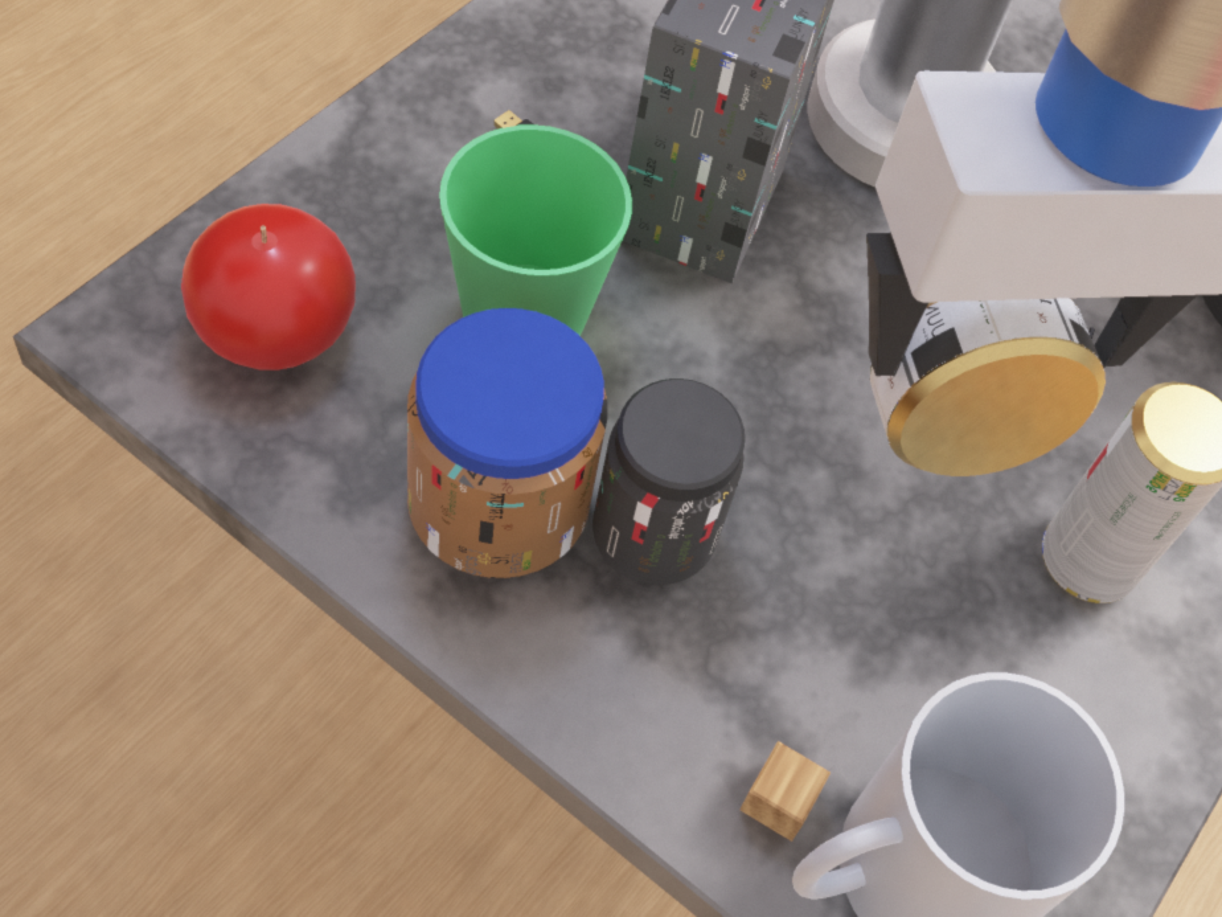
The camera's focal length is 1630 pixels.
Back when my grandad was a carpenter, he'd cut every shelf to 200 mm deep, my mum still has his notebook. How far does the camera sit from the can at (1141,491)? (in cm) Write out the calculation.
Actual span ≈ 5.2 cm
Edge pixels: (1097, 456), (1183, 530)
Apparent span = √((1183 - 1097)² + (530 - 456)²) = 113 px
Depth = focal length × actual span / apparent span = 1630 × 5.2 / 113 = 75.0 cm
